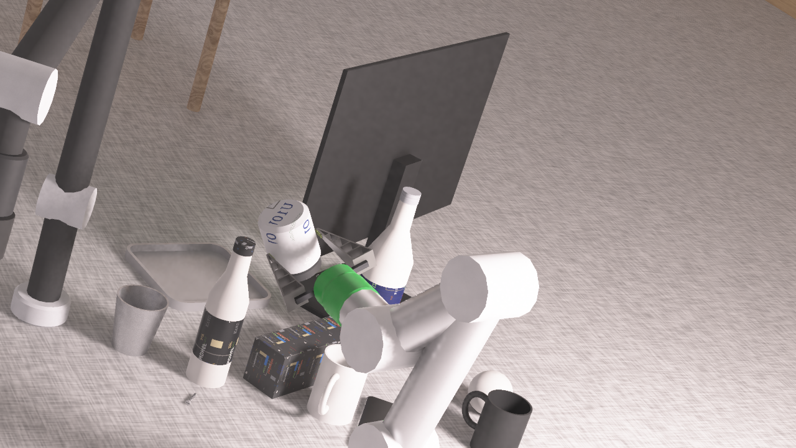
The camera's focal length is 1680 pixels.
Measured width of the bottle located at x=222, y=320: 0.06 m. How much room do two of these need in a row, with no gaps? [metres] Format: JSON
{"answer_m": 0.12}
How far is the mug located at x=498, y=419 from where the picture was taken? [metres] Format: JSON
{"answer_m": 2.57}
